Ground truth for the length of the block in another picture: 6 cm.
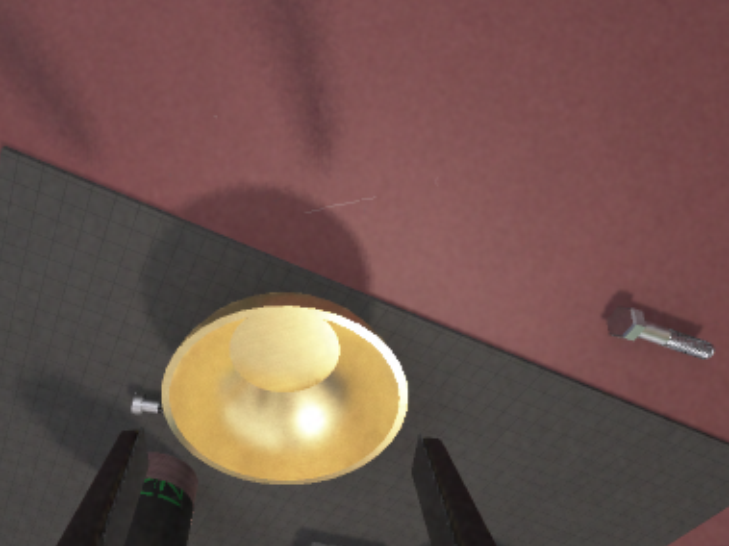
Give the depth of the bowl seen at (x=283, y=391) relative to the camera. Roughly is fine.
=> Around 21 cm.
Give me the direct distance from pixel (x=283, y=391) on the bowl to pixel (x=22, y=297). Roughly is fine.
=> Around 12 cm.
